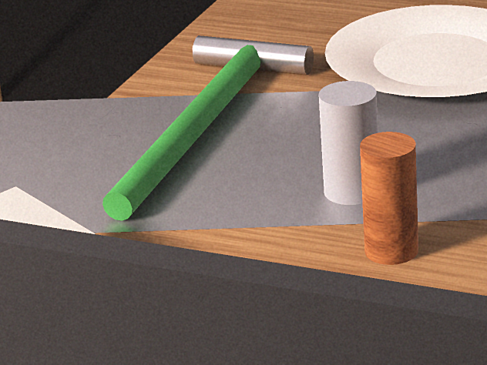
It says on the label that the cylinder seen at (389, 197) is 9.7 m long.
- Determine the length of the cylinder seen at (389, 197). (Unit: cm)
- 9.7 m can't be right. It looks like about 9.7cm.
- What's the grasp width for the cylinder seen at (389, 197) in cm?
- 3.9cm
